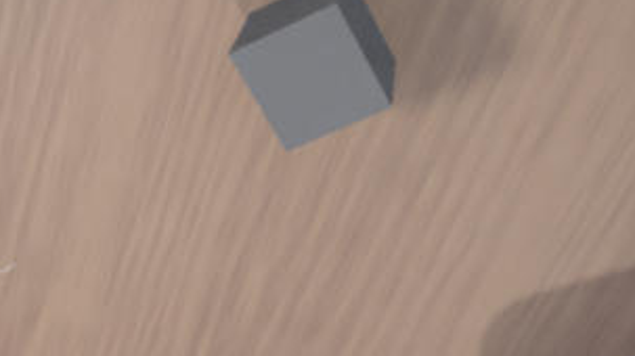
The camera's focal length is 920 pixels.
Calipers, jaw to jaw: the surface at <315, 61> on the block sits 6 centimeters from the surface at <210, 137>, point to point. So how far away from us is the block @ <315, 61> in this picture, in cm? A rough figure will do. 22
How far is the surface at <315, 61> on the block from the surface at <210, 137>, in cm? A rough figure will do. 6
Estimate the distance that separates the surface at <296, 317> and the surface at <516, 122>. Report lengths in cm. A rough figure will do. 10
